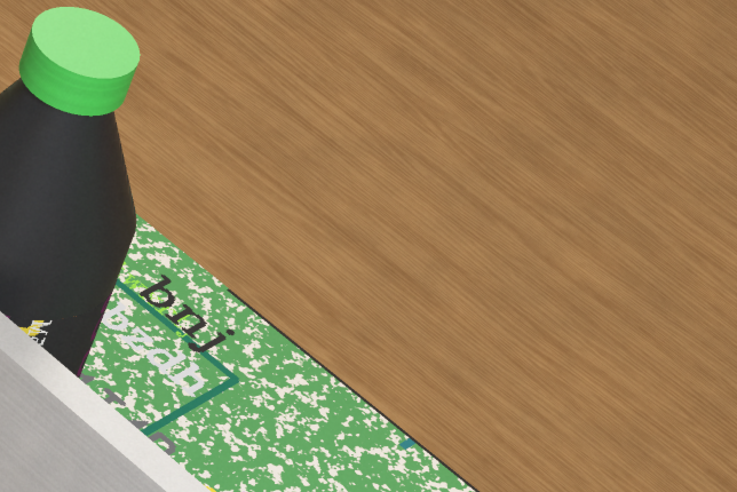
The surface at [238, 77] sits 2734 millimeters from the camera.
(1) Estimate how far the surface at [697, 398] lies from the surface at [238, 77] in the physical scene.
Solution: 403 millimeters
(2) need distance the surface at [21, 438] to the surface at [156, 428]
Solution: 171 millimeters
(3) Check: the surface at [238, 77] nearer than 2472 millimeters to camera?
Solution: No
